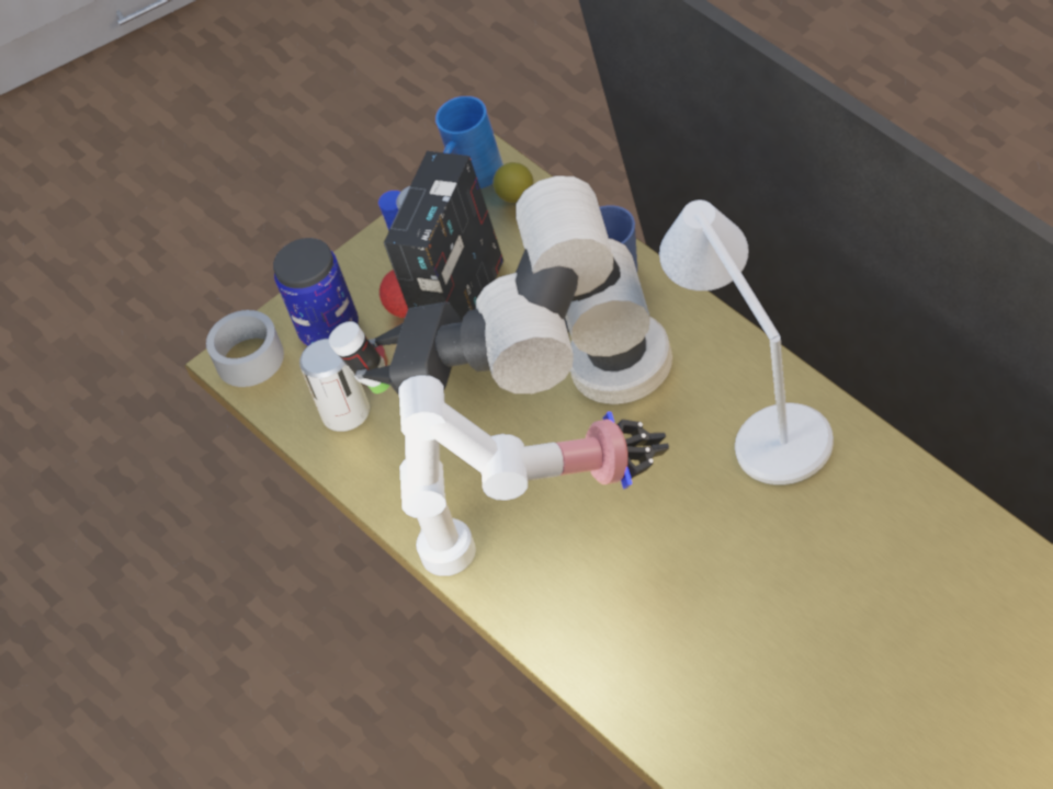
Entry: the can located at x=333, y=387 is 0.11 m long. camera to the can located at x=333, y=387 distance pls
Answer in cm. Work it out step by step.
Real size ≈ 11.0 cm (given)
Edges: (316, 342), (352, 427)
Apparent size = sqrt((352 - 316)^2 + (427 - 342)^2) = 92 px
Focal length ≈ 3190 px
Depth = focal length * real size / apparent size = 3190 * 11.0 / 92 = 381.4 cm
